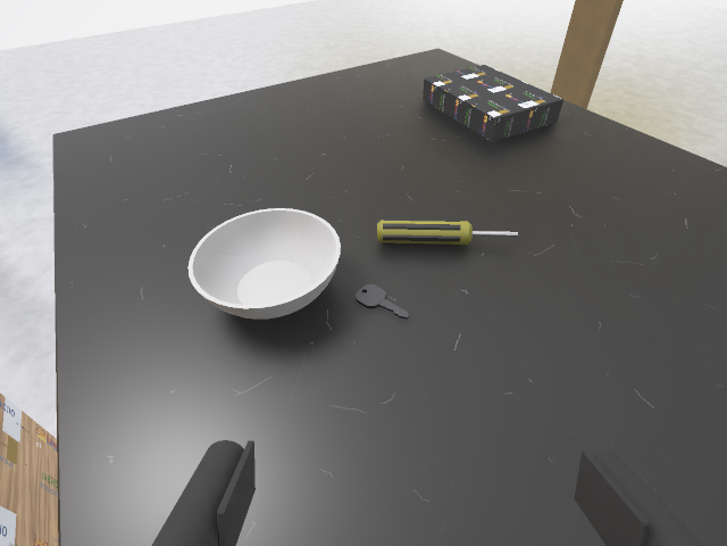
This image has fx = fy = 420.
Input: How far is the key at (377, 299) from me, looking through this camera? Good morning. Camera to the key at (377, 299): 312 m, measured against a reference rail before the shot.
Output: It looks closer to 312 millimeters, so I'd double-check that 312 m.
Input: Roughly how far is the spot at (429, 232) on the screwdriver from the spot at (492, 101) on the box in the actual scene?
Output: around 253 millimeters
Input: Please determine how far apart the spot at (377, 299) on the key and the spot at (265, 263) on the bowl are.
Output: around 101 millimeters
